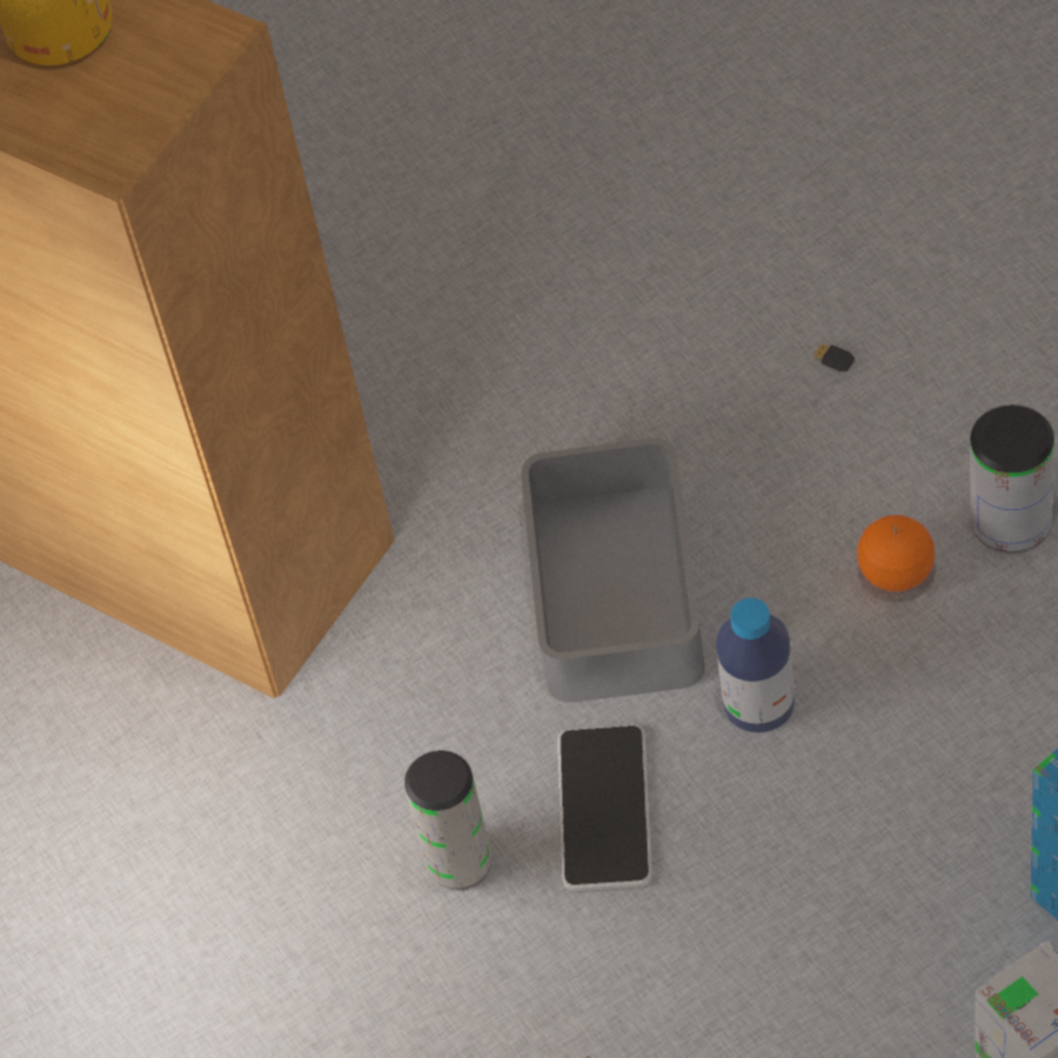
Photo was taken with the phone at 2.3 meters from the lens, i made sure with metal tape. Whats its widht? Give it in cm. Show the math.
Depth = 230.0 cm, as given
Opposite edges: (560, 809), (648, 805)
Apparent size = sqrt((648 - 560)^2 + (809 - 805)^2) = 88 px
Focal length: about 3600 px
True size = depth * apparent size / focal length = 230.0 * 88 / 3600 = 5.6 cm
